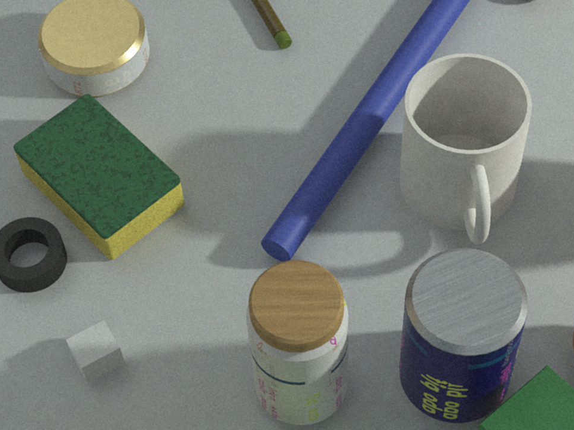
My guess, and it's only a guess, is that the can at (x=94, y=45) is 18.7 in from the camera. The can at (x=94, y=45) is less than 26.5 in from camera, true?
No
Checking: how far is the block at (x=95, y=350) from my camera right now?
34.5 in or so.
